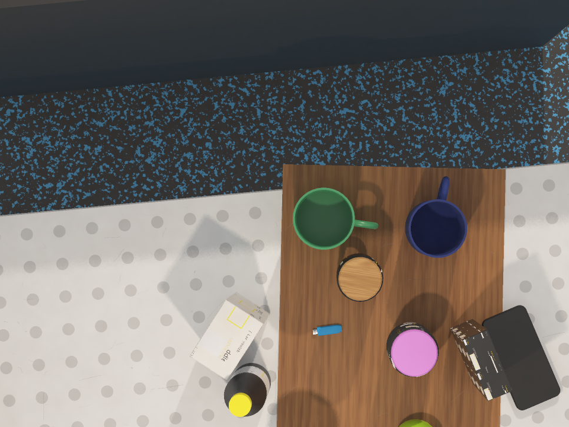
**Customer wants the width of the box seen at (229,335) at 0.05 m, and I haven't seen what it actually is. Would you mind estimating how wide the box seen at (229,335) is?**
Roughly 0.06 m.

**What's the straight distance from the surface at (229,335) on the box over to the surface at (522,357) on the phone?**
Roughly 0.47 m.

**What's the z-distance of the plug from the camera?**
Roughly 1.83 m.

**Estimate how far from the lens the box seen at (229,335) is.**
Roughly 1.66 m.

